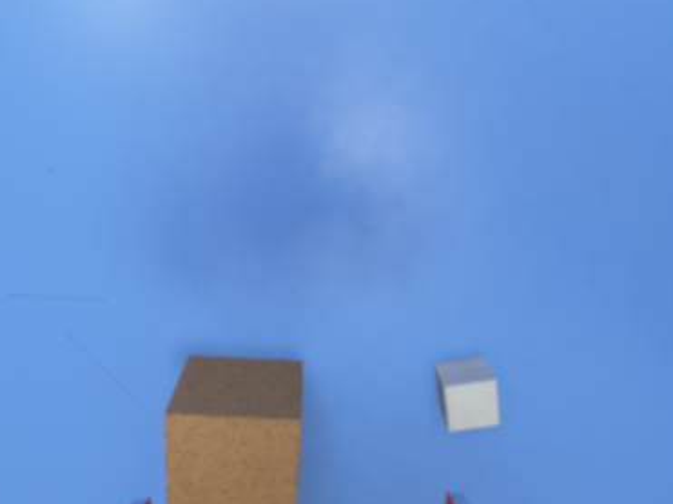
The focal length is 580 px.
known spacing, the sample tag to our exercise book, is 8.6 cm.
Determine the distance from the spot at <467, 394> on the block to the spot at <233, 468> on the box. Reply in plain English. Around 10.3 cm.
